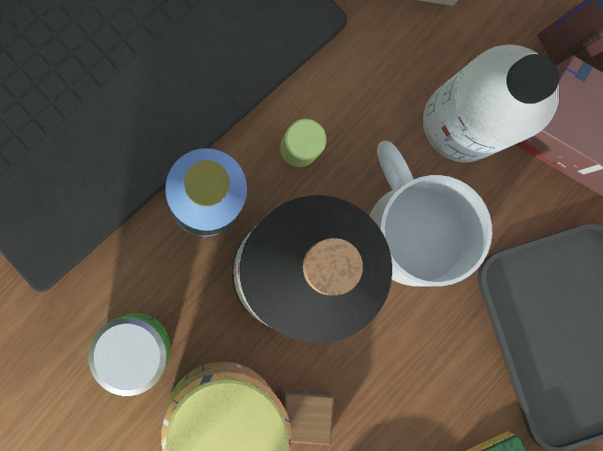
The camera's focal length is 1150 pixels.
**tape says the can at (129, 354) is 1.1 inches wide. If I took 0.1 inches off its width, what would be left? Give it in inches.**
Going by the figure you gave, it's 1 inch.

